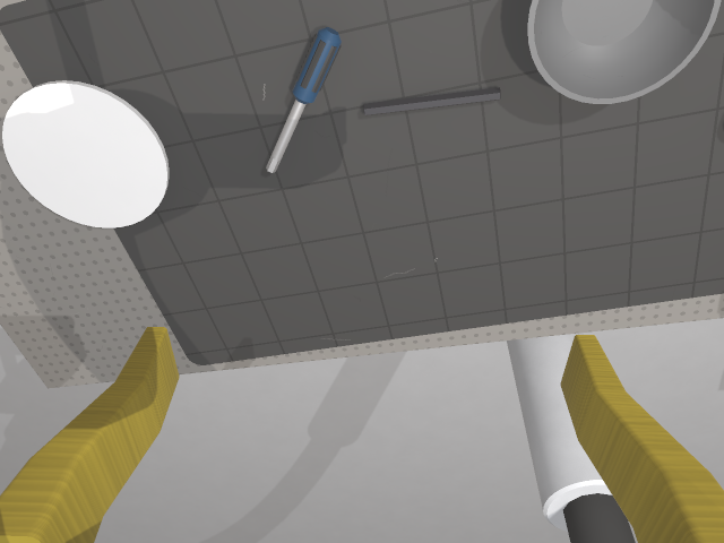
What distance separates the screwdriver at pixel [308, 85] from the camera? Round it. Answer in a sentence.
The depth is 33 cm.
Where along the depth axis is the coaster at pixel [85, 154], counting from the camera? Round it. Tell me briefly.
About 37 cm from the camera.
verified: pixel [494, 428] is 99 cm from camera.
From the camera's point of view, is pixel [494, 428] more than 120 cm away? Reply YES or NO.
NO.
